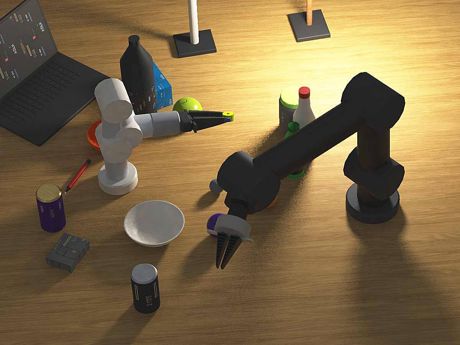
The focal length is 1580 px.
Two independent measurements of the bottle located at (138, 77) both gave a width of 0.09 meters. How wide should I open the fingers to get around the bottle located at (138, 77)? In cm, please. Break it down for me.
Physical size = 9.0 cm, as given
Answer: 9.0 cm
